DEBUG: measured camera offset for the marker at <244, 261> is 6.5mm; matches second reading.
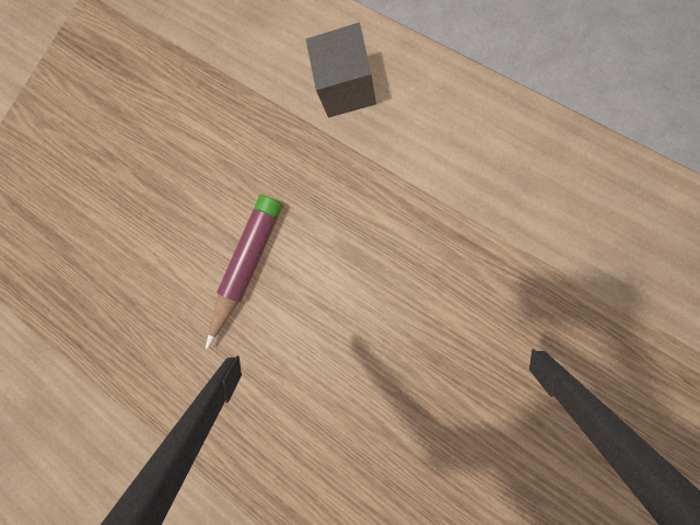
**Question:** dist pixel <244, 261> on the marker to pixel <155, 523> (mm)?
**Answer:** 166mm

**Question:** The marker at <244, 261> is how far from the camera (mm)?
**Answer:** About 232mm, going by the photo. Is 6.5mm a typo?

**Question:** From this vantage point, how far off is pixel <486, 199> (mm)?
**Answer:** 228mm

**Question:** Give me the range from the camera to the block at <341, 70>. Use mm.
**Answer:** 214mm

